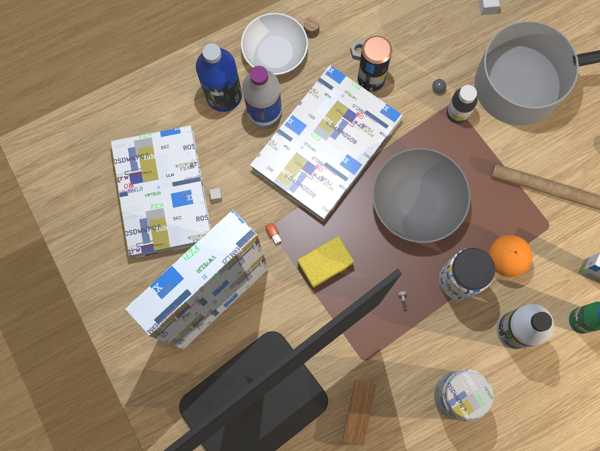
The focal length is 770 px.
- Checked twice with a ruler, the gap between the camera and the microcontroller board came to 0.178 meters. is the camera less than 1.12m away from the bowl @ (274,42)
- no
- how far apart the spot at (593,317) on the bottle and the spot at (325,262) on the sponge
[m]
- 0.46m
